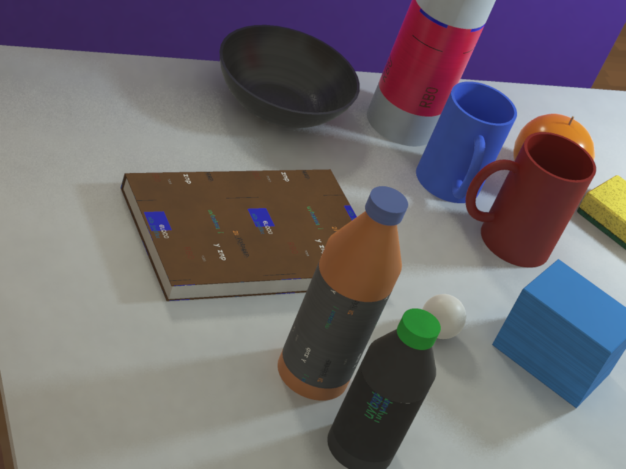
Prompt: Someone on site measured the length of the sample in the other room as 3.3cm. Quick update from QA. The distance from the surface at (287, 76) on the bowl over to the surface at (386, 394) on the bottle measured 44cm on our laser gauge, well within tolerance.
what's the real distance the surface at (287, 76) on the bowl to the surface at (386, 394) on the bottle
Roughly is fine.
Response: 44cm

